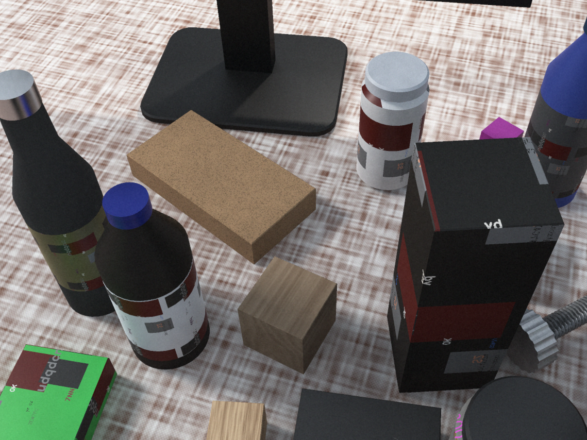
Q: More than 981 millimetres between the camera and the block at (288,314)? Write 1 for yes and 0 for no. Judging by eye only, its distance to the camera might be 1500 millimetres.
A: 0
